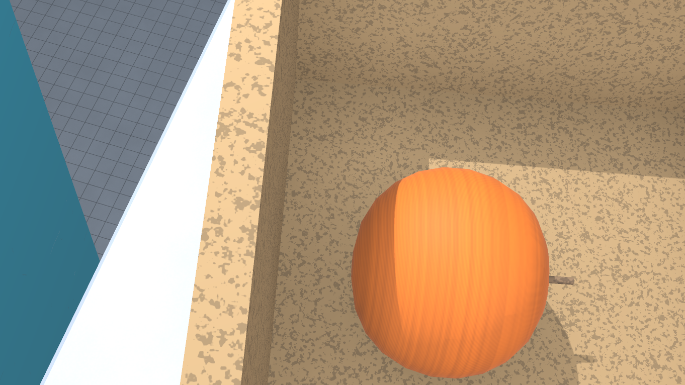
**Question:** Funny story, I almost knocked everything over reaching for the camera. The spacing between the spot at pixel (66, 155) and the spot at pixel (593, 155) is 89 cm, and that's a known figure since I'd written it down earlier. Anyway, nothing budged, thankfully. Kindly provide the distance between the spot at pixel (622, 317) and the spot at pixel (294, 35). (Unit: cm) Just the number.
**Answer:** 14

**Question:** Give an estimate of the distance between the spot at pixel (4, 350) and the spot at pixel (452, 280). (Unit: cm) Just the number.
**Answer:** 56

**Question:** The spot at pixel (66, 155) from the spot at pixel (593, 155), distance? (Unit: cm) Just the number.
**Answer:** 89

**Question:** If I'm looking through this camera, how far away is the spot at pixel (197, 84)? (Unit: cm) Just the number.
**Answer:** 32

